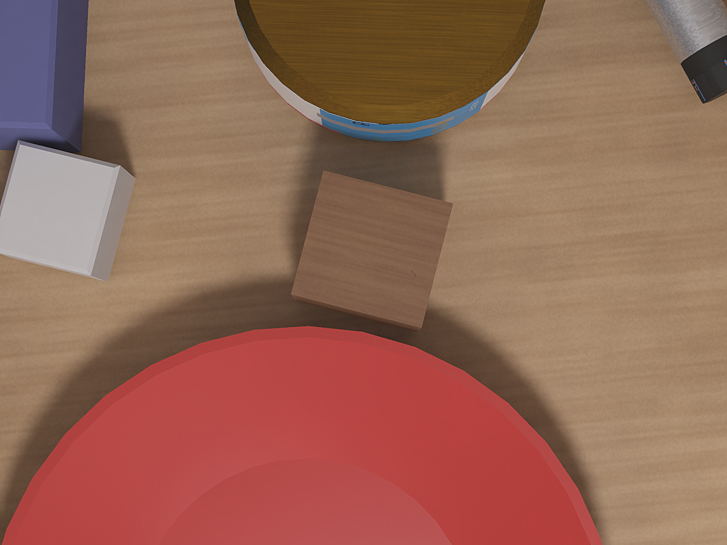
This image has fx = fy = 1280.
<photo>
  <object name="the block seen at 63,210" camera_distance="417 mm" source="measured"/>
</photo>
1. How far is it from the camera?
In camera coordinates, the block seen at 63,210 has a depth of 417 mm.
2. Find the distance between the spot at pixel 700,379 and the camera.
The distance from the camera to the spot at pixel 700,379 is 444 mm.
